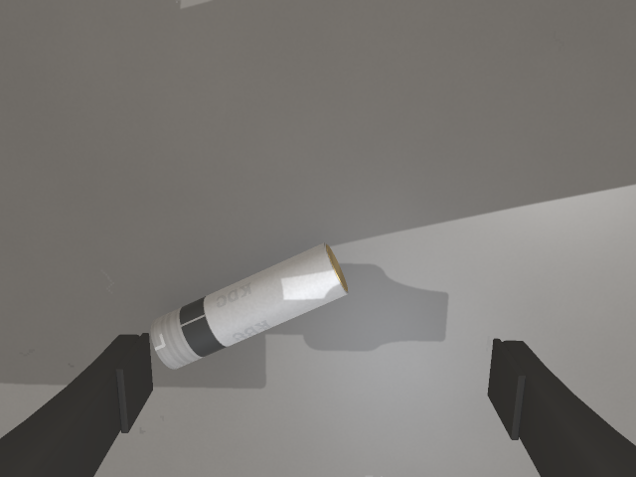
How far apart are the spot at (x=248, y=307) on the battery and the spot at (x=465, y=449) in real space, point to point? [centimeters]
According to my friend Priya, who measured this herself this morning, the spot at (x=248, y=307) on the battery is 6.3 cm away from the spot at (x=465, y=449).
6.3 cm
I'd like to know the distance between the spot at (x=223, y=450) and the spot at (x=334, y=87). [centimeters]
8.6 cm
